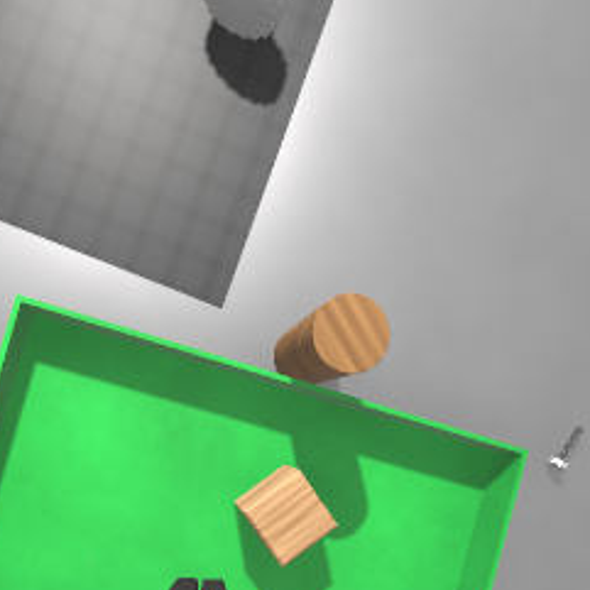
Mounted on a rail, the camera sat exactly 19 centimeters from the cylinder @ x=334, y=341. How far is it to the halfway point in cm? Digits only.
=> 9.5
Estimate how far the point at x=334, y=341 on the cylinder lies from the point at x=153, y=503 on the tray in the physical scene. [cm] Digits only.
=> 11.2
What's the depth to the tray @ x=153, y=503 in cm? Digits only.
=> 21.7
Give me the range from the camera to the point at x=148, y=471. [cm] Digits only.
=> 22
